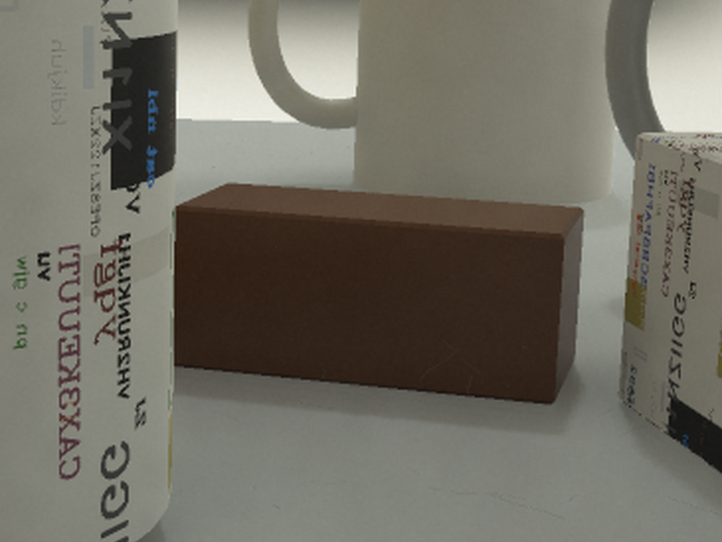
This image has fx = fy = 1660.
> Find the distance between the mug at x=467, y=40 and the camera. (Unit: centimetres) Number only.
51.2
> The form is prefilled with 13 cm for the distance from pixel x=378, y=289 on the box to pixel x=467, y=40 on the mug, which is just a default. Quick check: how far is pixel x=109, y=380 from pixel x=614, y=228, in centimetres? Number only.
30.8
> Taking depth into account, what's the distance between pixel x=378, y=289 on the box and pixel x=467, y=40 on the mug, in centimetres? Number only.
22.2
